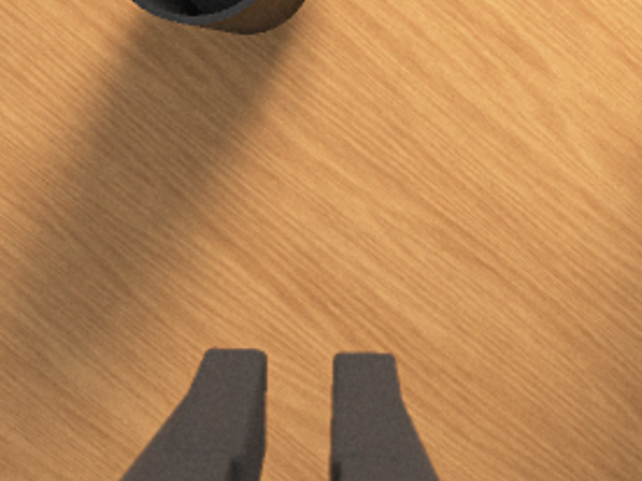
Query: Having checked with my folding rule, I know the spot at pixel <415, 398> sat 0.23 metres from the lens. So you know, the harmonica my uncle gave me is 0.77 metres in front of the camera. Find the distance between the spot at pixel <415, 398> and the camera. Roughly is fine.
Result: 0.23 metres
